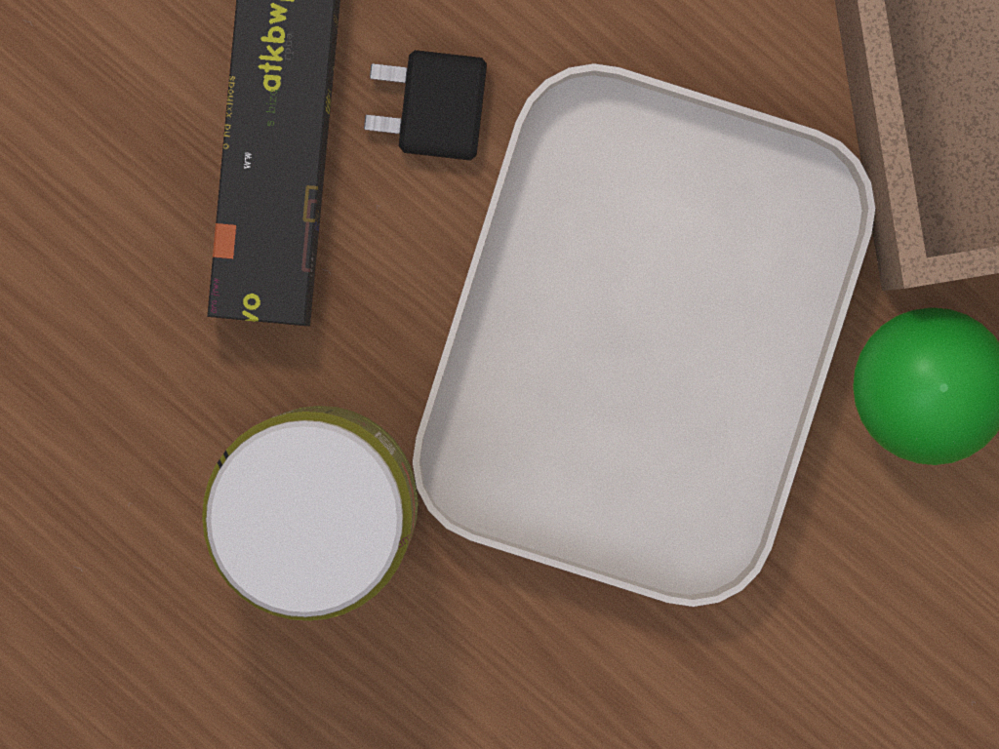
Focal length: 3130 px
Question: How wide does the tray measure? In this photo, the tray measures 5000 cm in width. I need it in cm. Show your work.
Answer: 5000 cm can't be right, so I'll go by the picture.
Depth ≈ 133.4 cm
Edge pixels: (467, 279), (820, 391)
Span in pixels = √((820 − 467)² + (391 − 279)²) = 370 px
Real span = depth × span in pixels ÷ focal length = 133.4 × 370 ÷ 3130 = 15.8 cm
